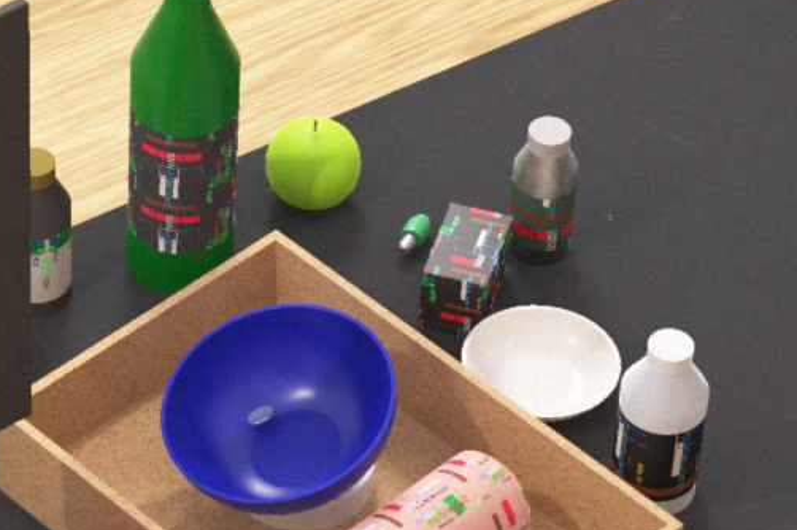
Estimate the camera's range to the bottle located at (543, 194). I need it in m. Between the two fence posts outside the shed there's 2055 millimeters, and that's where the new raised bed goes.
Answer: 3
